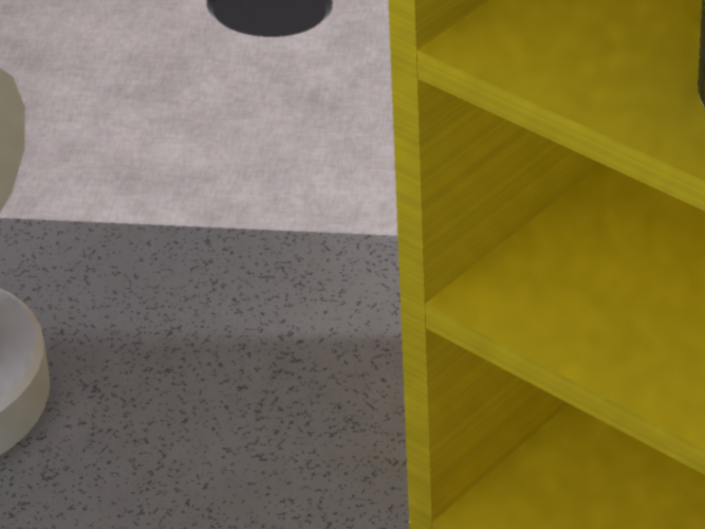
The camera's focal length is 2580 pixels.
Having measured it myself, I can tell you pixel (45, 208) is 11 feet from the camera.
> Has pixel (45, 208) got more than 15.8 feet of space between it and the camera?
no
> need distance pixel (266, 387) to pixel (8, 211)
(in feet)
5.2 feet
